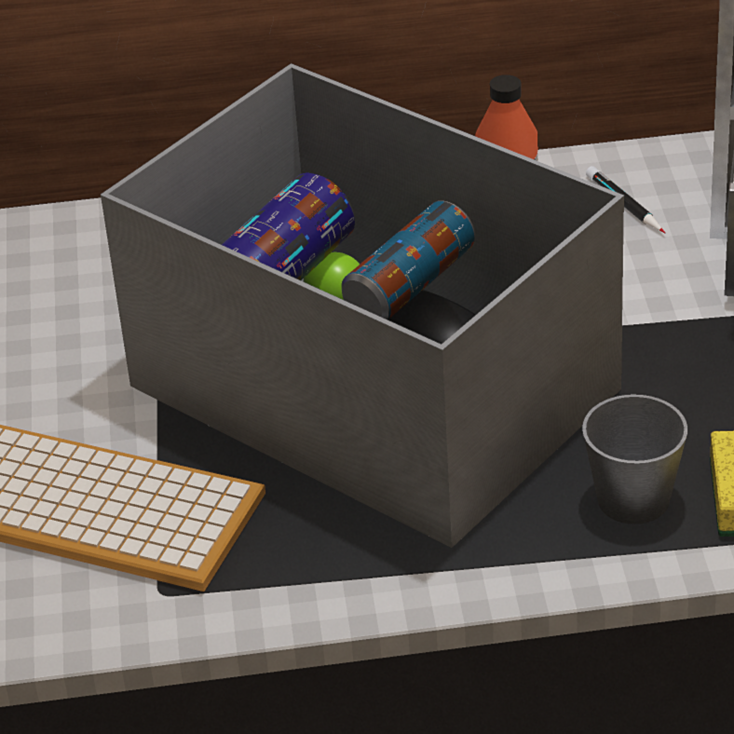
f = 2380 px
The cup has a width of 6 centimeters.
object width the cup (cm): 6
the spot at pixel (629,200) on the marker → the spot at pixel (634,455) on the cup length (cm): 30
